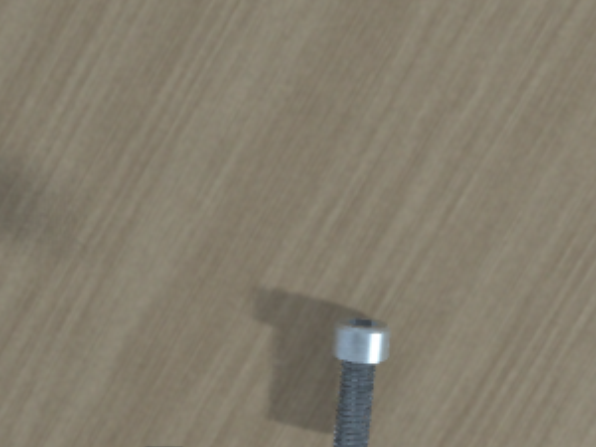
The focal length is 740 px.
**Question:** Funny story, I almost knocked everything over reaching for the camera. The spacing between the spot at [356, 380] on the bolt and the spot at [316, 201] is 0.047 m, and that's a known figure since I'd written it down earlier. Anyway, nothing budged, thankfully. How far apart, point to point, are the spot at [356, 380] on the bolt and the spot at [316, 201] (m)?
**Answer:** The distance from the spot at [356, 380] on the bolt to the spot at [316, 201] is 0.047 m.

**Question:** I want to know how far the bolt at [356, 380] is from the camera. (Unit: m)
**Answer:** The camera is separated from the bolt at [356, 380] by 0.187 m.

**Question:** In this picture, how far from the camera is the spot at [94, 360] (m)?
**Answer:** The depth of the spot at [94, 360] is 0.21 m.

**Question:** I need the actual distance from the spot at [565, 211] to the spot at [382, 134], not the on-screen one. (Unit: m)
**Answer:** Taking depth into account, the spot at [565, 211] and the spot at [382, 134] are 0.052 m apart.

